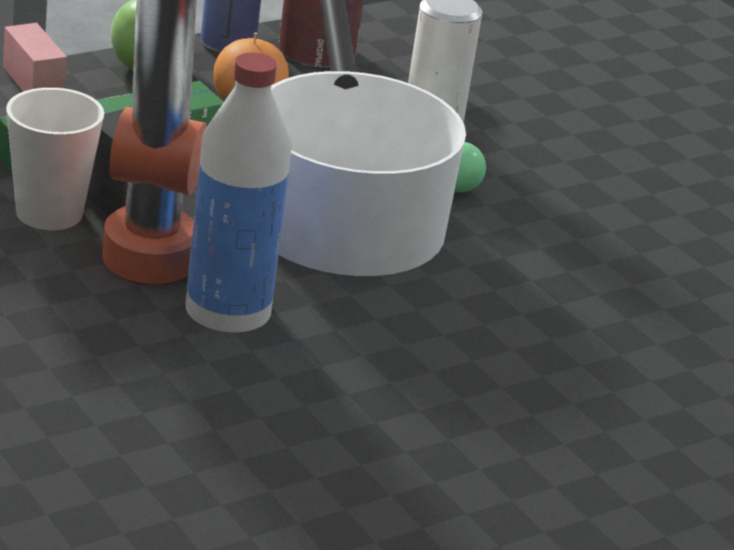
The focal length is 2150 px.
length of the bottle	0.22 metres.
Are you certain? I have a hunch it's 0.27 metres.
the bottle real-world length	0.22 metres.
